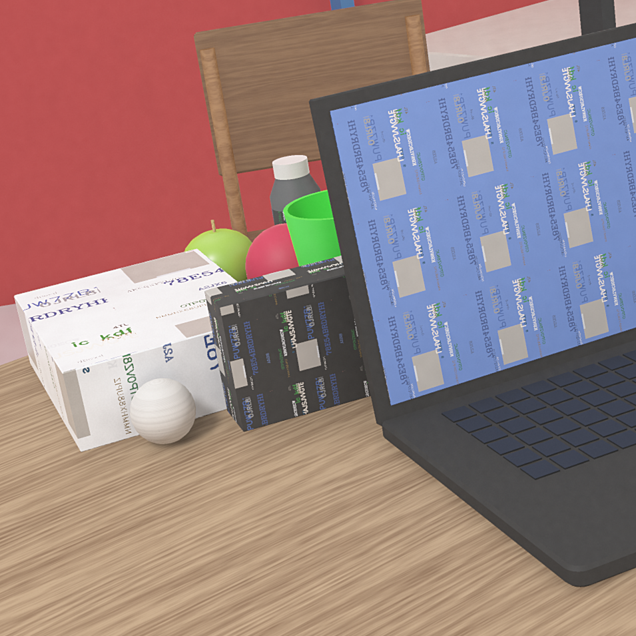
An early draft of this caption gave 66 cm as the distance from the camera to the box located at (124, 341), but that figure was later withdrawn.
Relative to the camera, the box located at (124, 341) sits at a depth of 94 cm.
